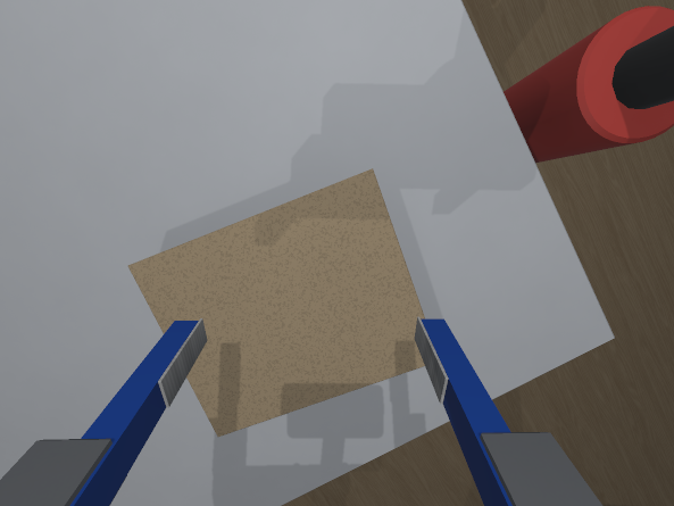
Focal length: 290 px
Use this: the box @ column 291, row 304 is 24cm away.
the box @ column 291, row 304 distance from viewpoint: 24cm
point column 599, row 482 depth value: 129.9cm
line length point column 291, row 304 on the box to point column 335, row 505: 155.2cm
